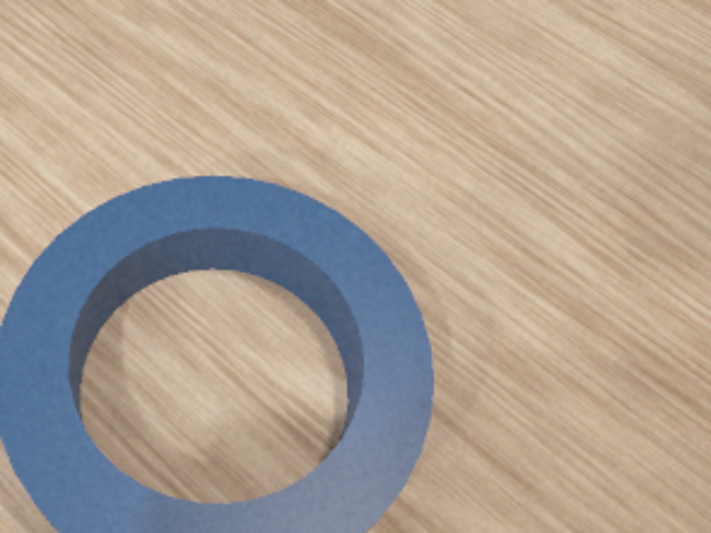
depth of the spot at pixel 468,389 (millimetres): 228
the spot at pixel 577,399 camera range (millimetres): 233
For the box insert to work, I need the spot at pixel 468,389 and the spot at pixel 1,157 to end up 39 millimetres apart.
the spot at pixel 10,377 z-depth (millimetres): 179
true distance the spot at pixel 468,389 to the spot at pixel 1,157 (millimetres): 166
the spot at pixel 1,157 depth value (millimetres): 237
